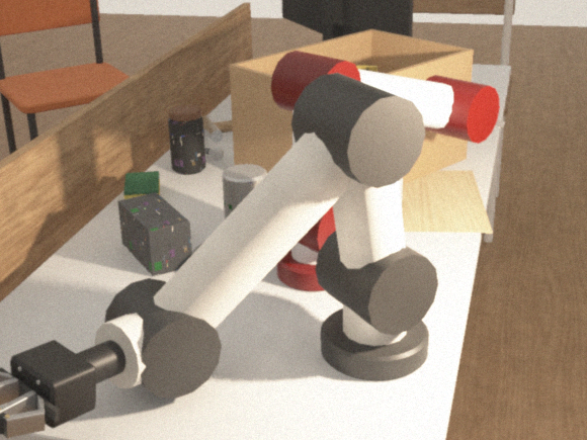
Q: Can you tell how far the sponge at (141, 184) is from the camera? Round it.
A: 163 cm
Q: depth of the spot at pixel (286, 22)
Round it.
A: 607 cm
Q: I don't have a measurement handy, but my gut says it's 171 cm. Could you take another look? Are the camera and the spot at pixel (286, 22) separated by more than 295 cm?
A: Yes
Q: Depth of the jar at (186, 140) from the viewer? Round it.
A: 171 cm
